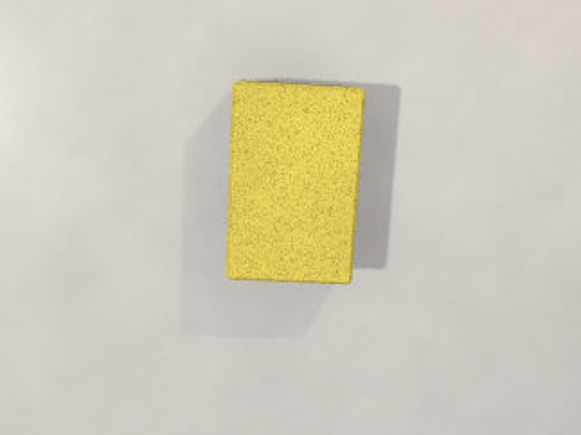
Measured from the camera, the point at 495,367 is 17.1 in away.
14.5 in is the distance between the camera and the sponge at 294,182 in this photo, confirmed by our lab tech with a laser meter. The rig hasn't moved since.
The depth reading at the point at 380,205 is 16 in.
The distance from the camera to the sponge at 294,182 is 14.5 in.
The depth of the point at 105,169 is 15.7 in.
